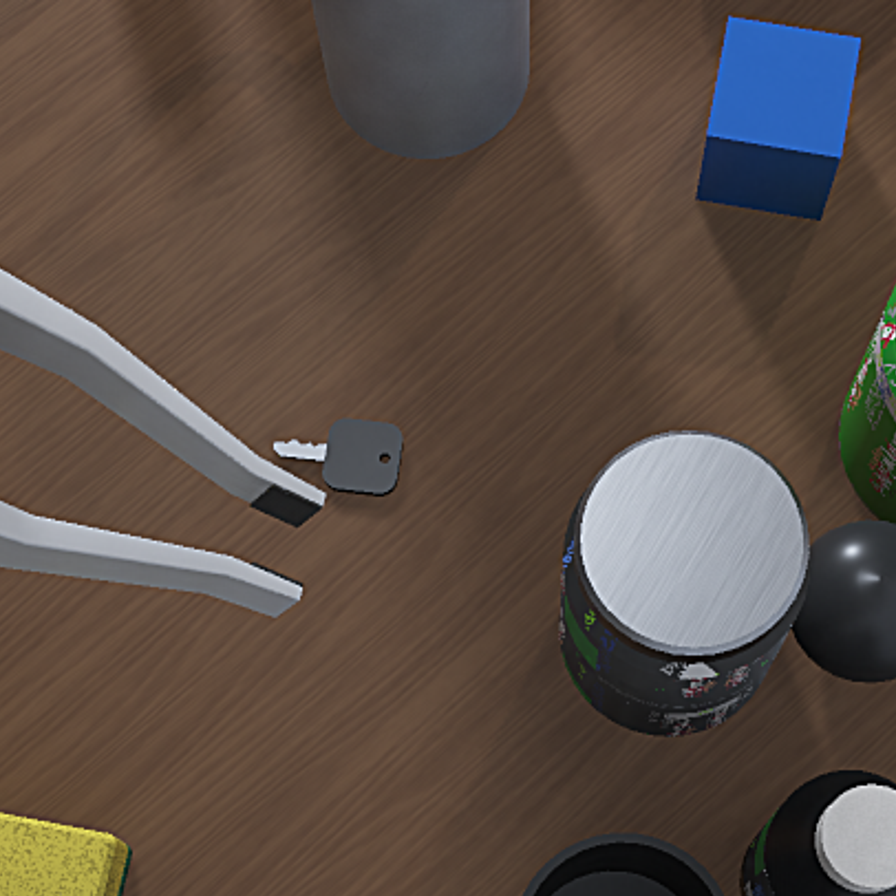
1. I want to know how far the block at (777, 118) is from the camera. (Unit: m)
I'd say 0.666 meters.
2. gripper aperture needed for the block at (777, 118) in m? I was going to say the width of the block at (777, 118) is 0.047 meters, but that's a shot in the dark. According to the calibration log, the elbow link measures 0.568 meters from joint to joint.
Approximately 0.048 meters.
